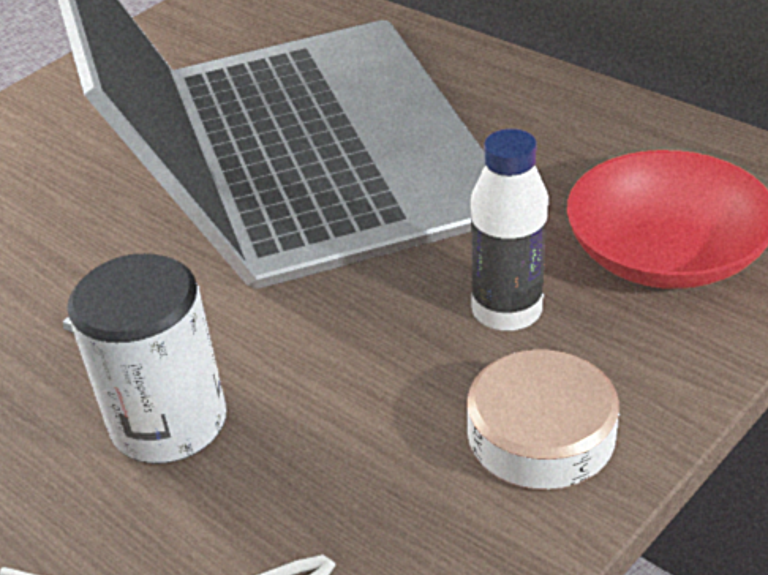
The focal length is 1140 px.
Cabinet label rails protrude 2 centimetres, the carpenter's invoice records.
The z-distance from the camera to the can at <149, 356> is 62 centimetres.
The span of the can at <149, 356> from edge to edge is 7 centimetres.
